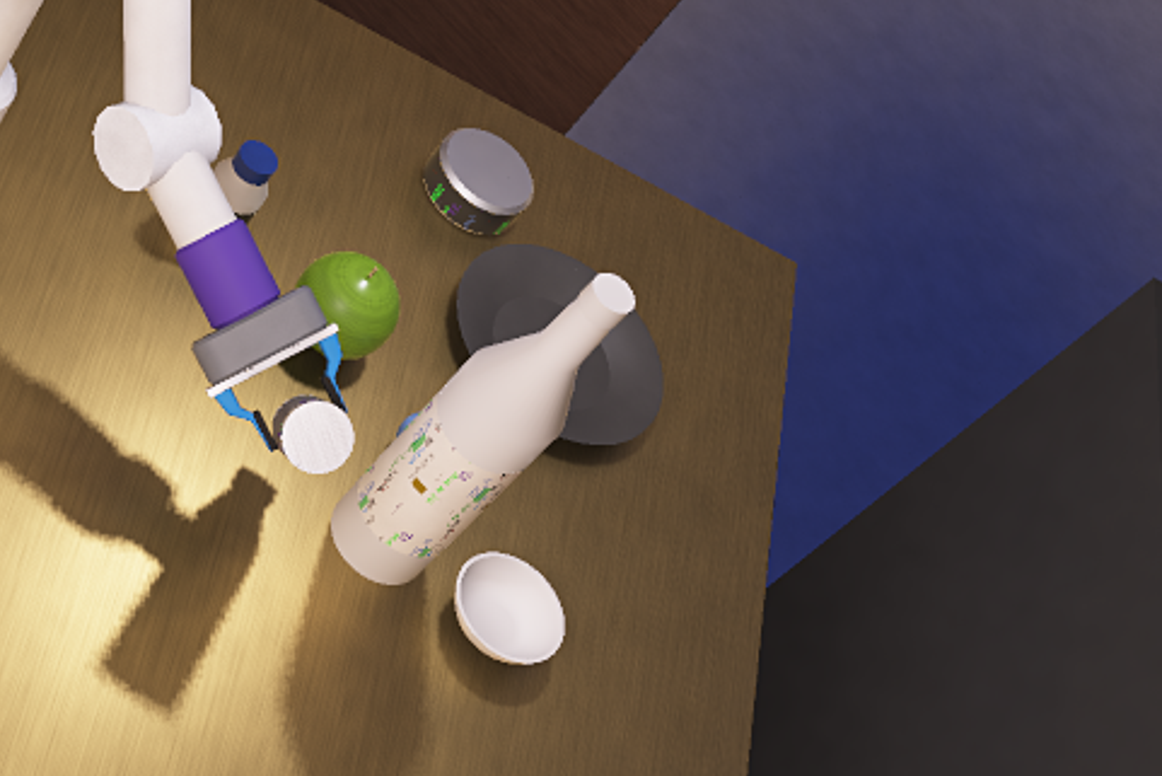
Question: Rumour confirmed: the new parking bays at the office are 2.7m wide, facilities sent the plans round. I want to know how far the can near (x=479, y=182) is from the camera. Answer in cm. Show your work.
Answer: True size ≈ 8.3 cm
Endpoints: (440, 143), (516, 219)
Size in pixels = √((516 - 440)² + (219 - 143)²) = 107 px
Focal length ≈ 2390 px
Depth = focal length × true size / size in pixels = 2390 × 8.3 / 107 = 185.4 cm
